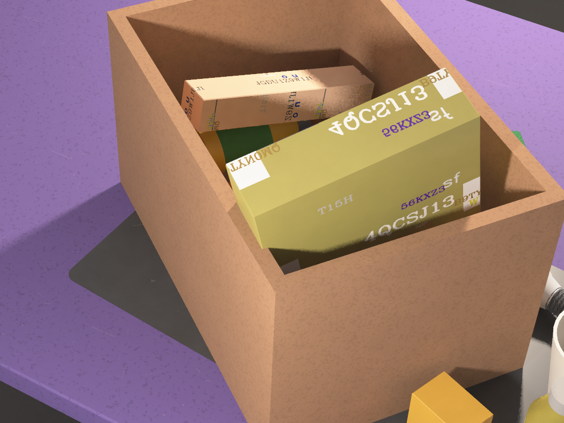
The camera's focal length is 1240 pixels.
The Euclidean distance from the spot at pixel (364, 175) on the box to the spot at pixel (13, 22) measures 72.5 centimetres.
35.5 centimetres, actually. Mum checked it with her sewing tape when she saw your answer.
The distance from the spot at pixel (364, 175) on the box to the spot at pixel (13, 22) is 35.5 centimetres.
